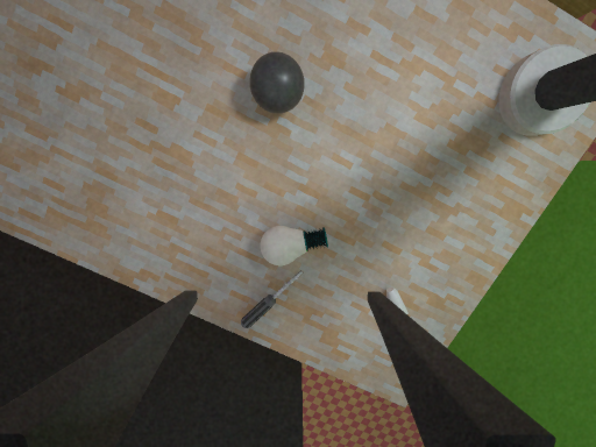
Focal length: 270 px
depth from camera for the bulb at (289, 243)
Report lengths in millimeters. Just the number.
297
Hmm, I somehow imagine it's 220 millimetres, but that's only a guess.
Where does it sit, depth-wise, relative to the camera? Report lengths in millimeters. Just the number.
297
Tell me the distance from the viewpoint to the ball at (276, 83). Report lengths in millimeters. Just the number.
251
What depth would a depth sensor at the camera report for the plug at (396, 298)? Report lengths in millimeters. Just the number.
340
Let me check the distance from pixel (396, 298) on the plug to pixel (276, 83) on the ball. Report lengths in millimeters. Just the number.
286
